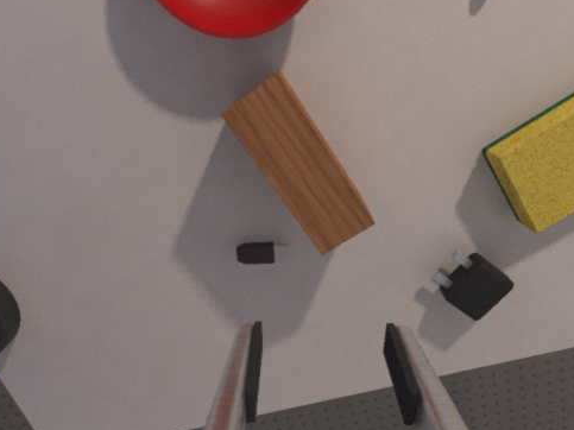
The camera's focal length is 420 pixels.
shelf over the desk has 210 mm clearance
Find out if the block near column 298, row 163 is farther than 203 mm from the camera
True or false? true
